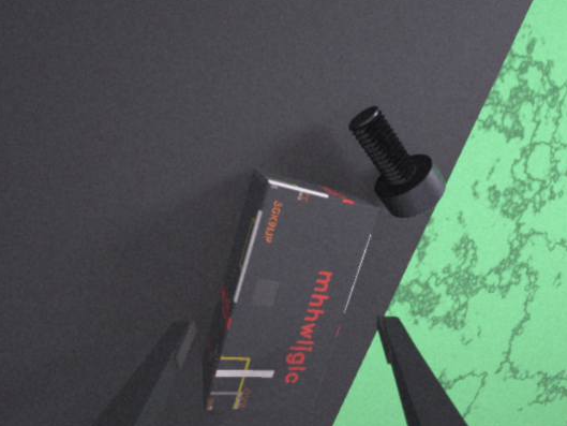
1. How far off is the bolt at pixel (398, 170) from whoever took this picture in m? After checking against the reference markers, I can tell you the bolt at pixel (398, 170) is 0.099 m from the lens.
0.099
